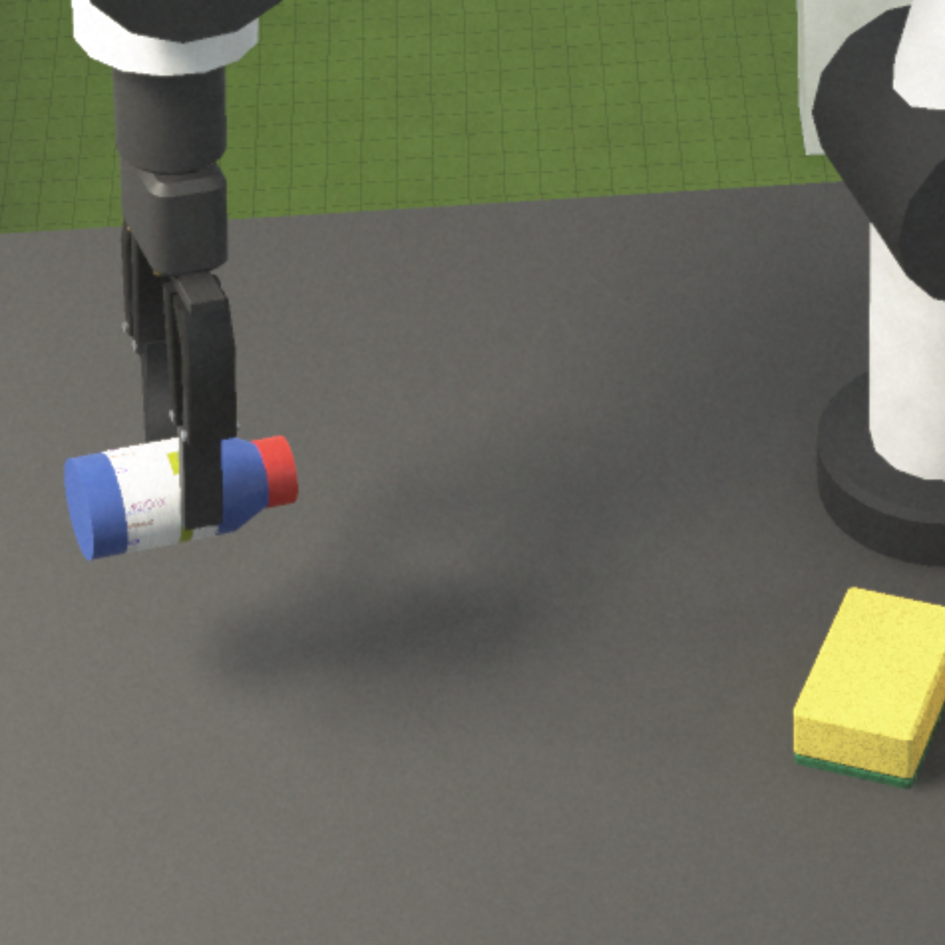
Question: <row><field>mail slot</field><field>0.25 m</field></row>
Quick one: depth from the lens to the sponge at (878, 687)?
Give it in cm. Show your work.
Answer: True size ≈ 6.0 cm
Opposite edges: (816, 661), (941, 712)
Size in the image = √((941 − 816)² + (712 − 661)²) = 135 px
Focal length ≈ 3460 px
Depth = focal length × true size ÷ size in the image = 3460 × 6.0 ÷ 135 = 153.8 cm
